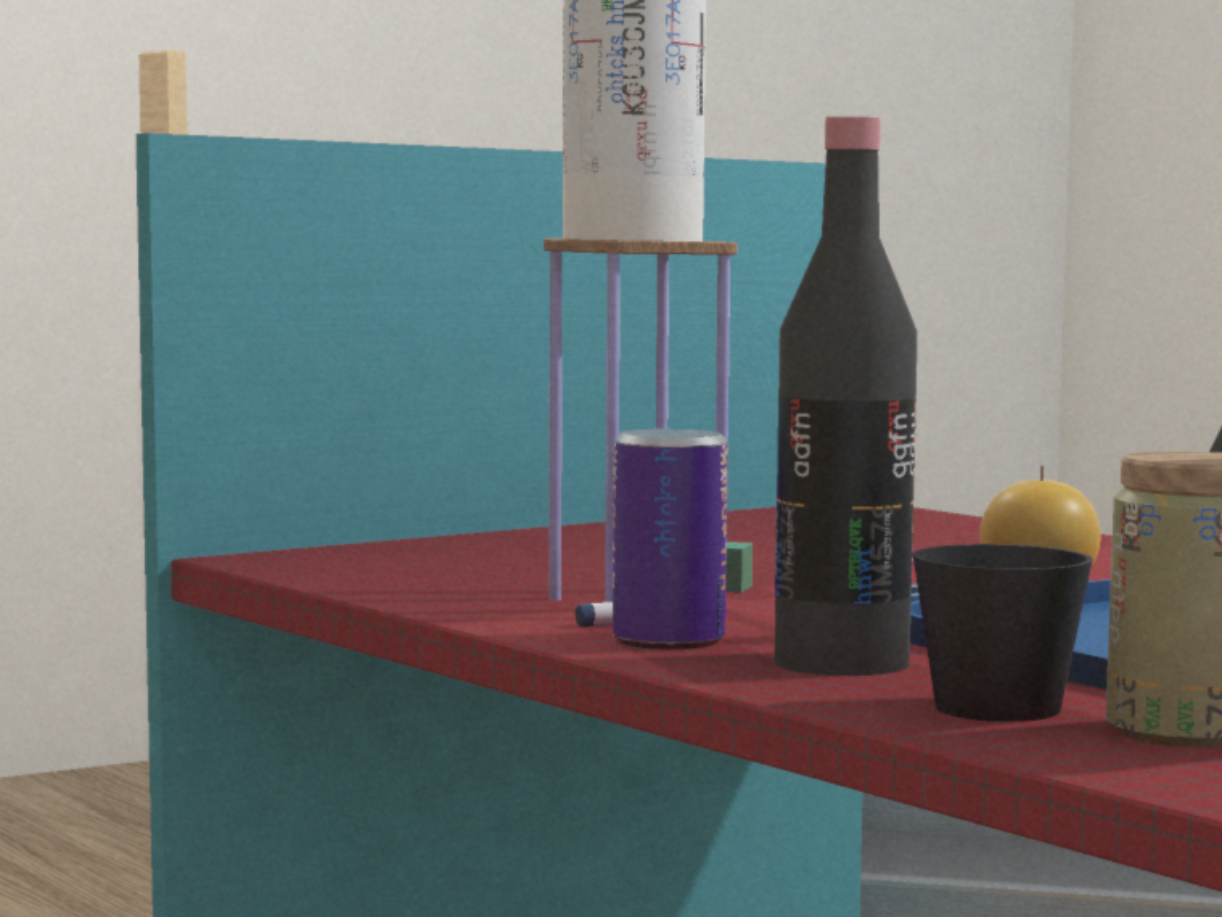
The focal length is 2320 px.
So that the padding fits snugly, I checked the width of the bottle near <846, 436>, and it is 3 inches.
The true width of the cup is 3 inches.
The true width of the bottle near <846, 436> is 3 inches.
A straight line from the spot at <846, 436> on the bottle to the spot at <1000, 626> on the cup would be 7 inches long.
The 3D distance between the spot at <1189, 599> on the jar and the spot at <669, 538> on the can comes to 14 inches.
